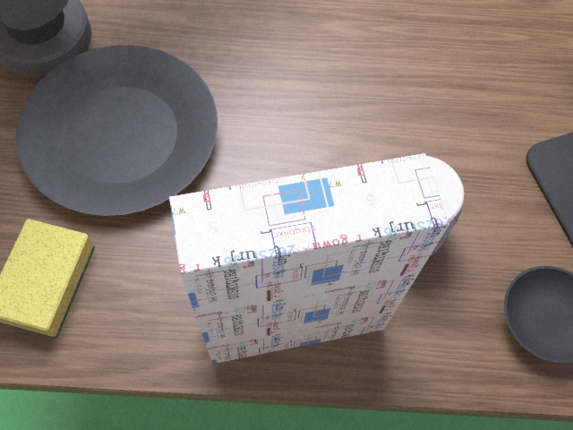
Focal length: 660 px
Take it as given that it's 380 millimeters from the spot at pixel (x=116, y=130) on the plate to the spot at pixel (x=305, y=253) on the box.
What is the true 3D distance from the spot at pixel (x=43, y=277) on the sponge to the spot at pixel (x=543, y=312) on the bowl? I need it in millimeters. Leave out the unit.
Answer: 469
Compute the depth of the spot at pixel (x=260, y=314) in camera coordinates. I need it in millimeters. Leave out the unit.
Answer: 493
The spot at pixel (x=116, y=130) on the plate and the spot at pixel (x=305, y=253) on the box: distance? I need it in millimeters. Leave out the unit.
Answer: 380
